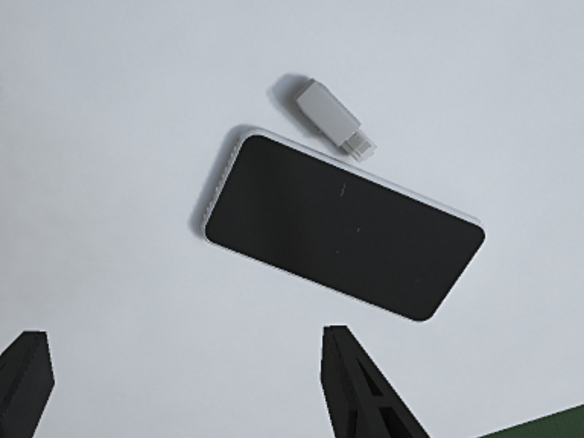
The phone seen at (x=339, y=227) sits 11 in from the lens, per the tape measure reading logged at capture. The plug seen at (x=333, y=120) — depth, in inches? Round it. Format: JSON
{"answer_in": 10}

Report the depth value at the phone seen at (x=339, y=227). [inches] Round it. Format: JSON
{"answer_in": 11}

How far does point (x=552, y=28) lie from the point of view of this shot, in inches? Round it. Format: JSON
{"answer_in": 10}

